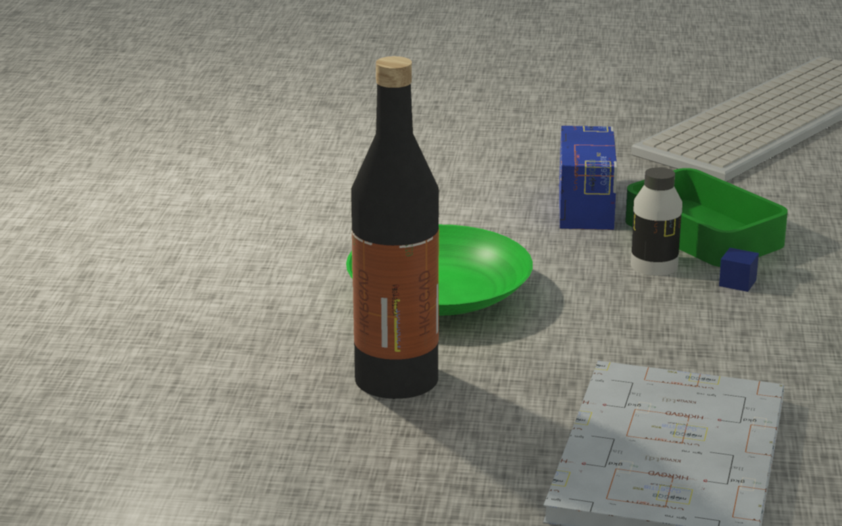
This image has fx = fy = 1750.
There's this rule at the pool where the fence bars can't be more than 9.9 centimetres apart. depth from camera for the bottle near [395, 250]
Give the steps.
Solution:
Real size ≈ 7.4 cm
Endpoints: (352, 227), (438, 227)
Size in pixels = 438 - 352 = 86 px
Depth = focal length · real size / size in pixels = 1750 · 7.4 / 86 = 150.6 cm
